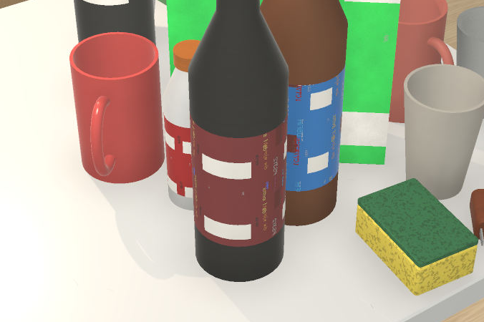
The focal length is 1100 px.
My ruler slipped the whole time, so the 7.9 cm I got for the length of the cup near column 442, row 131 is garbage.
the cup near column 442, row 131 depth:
95.1 cm
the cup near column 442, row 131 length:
10.9 cm
